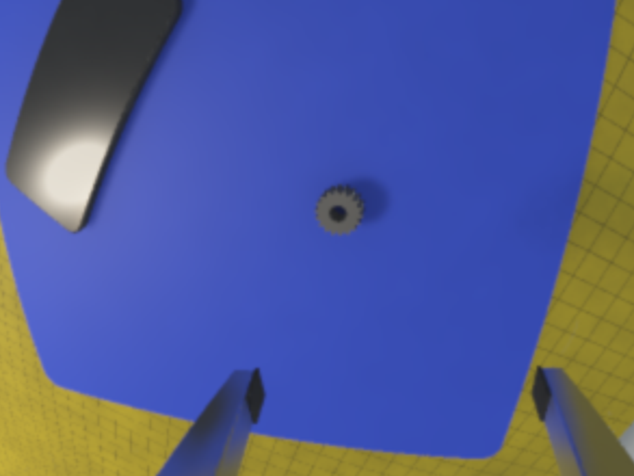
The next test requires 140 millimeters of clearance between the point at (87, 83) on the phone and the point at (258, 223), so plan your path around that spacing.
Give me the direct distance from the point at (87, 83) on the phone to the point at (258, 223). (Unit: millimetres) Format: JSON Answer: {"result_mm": 127}
